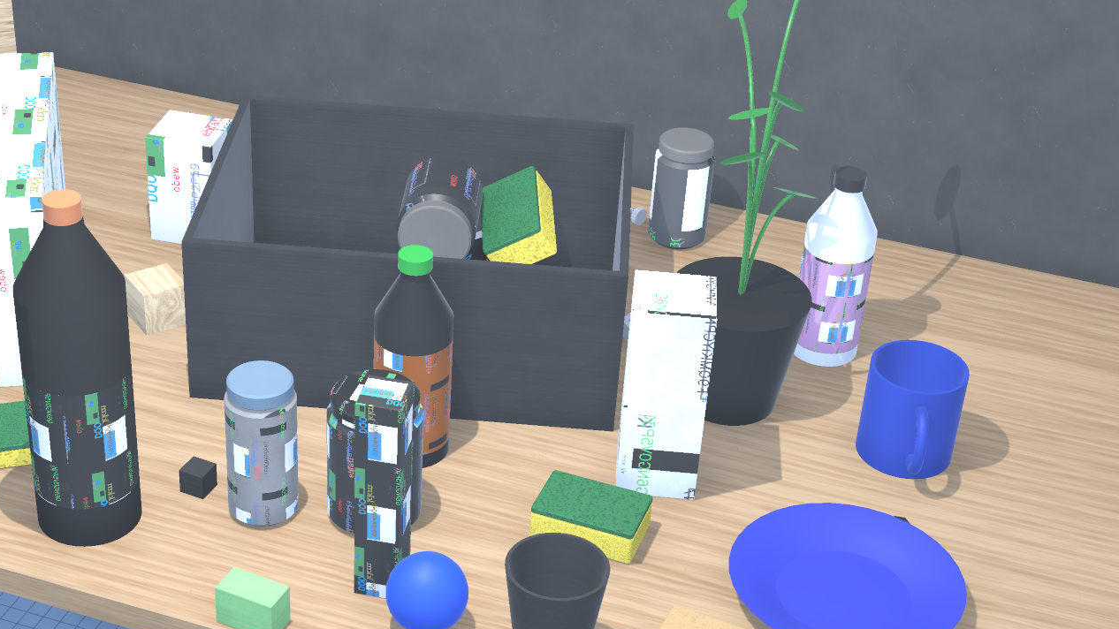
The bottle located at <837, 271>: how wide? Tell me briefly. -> Roughly 0.2 ft.
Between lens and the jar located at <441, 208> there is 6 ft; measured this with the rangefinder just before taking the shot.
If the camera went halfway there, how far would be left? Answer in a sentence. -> It works out to 3 ft.
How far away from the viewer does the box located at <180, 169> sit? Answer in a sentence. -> It's 6.5 ft away.
